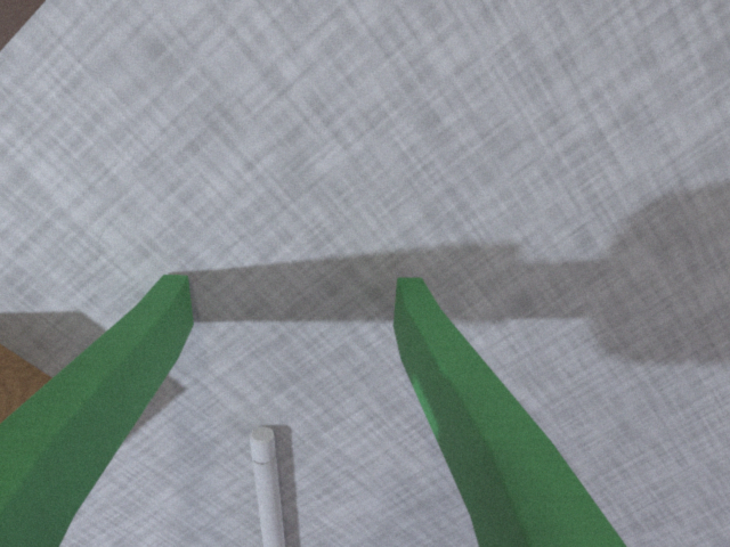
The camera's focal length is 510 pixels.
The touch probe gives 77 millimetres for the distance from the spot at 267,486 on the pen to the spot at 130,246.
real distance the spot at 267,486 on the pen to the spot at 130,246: 77 millimetres
